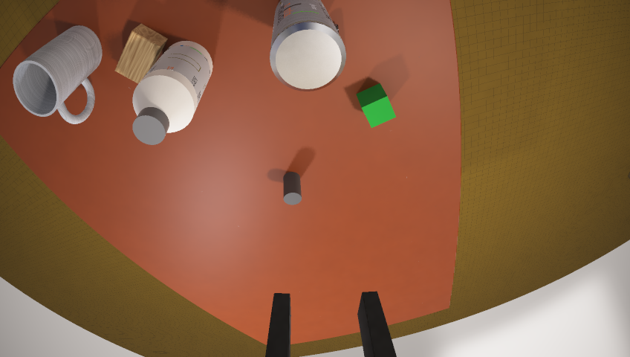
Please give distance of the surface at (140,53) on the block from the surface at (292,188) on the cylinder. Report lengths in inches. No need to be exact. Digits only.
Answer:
10
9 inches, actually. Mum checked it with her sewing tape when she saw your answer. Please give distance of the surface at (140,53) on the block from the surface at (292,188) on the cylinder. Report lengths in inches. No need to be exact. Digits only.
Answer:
9
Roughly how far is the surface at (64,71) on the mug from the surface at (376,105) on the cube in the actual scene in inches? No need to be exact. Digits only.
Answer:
12
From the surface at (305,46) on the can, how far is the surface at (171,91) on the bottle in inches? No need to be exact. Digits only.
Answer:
4
